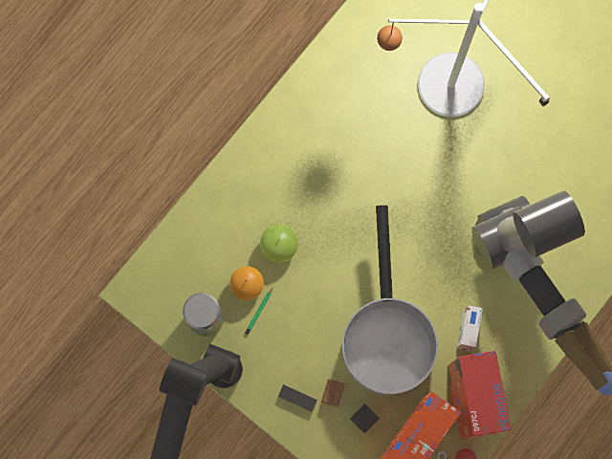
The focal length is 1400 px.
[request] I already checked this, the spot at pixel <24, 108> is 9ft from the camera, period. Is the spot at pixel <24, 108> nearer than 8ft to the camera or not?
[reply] No
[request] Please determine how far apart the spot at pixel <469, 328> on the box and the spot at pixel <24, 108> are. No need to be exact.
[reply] 4ft
